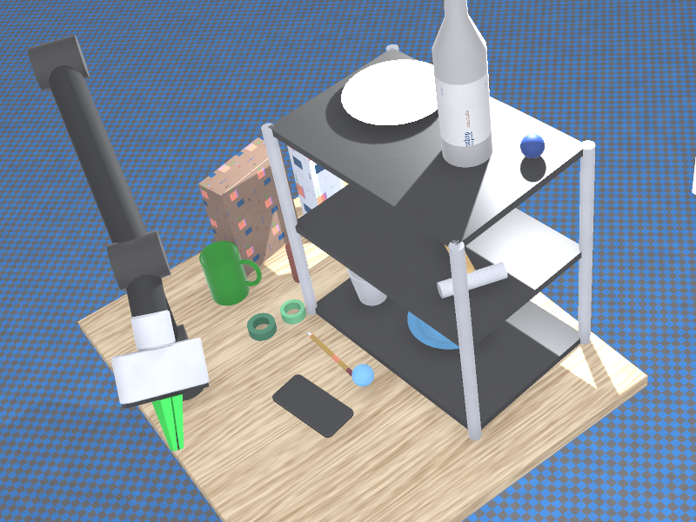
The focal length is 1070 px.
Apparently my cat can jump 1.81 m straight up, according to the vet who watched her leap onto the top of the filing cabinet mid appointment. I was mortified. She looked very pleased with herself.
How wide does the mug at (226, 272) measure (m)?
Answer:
0.12 m
